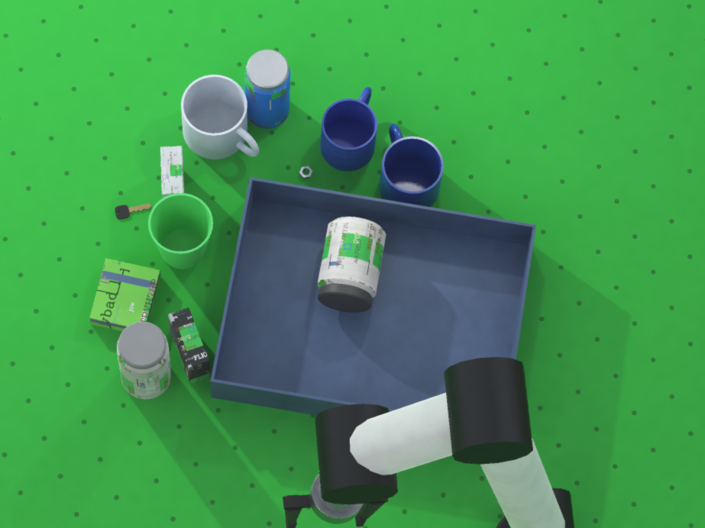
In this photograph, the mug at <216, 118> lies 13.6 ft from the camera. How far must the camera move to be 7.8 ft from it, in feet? That comes to 5.8 ft.
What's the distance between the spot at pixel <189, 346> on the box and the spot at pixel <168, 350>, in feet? 0.2 ft
